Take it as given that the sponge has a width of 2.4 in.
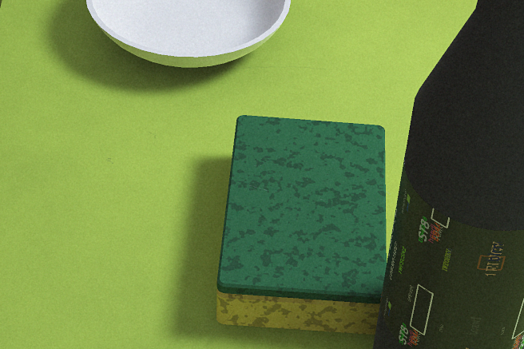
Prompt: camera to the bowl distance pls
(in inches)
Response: 22.4 in.

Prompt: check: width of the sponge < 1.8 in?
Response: No

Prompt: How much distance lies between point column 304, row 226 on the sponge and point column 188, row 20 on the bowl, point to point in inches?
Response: Straight line: 6.5 in.

